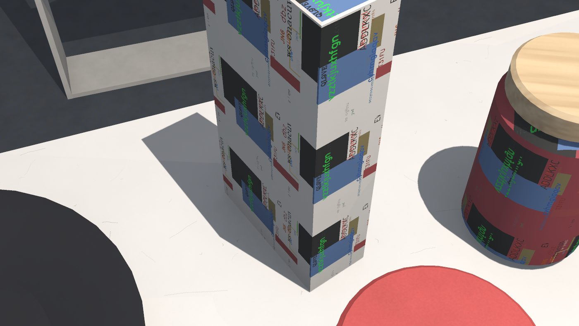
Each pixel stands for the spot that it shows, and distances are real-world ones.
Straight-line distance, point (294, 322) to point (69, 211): 137 mm.
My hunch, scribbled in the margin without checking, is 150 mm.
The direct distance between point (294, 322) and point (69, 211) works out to 137 mm.
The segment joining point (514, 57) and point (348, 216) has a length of 107 mm.
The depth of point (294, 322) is 350 mm.
